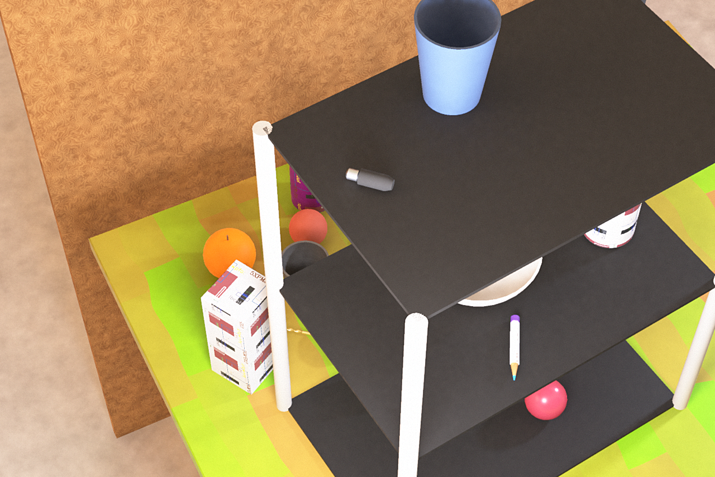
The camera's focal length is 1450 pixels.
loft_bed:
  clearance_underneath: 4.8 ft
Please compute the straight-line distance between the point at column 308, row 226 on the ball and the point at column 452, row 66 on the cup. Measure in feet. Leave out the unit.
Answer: 2.2
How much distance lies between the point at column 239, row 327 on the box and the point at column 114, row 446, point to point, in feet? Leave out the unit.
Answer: 4
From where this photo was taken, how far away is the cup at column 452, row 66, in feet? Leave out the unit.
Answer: 4.8
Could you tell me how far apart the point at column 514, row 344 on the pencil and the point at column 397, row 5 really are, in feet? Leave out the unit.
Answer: 2.9
